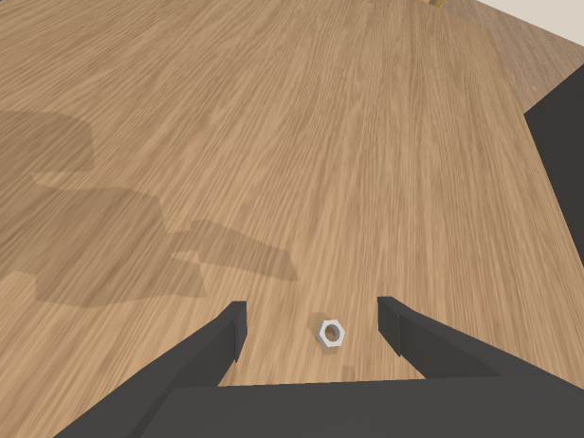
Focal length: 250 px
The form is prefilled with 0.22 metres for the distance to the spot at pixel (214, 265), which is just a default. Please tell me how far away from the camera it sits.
Around 0.179 metres
